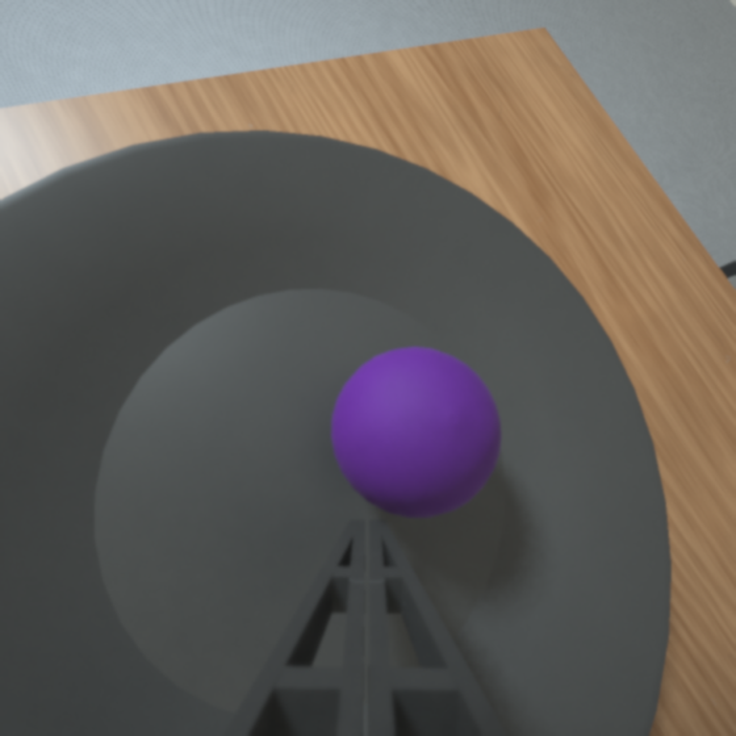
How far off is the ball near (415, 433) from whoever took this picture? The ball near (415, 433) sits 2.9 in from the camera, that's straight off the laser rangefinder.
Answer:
2.9 in
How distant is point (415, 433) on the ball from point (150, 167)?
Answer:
4.2 in
